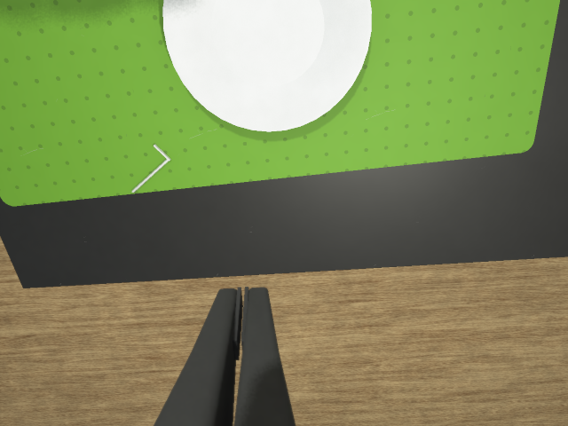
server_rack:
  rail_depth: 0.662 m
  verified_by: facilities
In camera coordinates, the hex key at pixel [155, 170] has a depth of 0.401 m.
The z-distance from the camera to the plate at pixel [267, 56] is 0.353 m.
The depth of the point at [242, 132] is 0.388 m.
